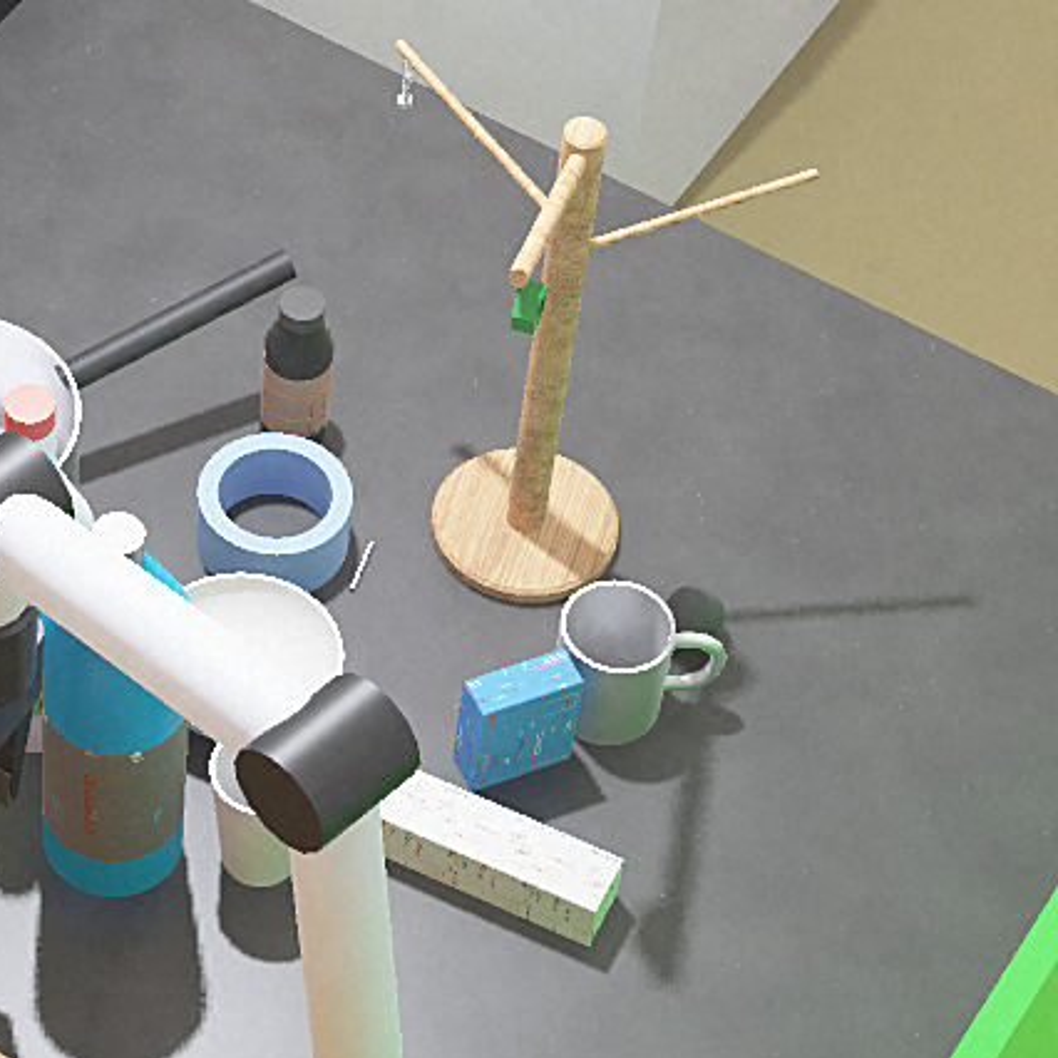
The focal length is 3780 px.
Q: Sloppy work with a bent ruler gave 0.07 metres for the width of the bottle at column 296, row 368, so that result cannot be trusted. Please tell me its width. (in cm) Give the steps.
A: Depth ≈ 250.7 cm
Edge pixels: (265, 361), (332, 366)
Apparent size = √((332 − 265)² + (366 − 361)²) = 67 px
Real size = depth × apparent size ÷ focal length = 250.7 × 67 ÷ 3780 = 4.4 cm
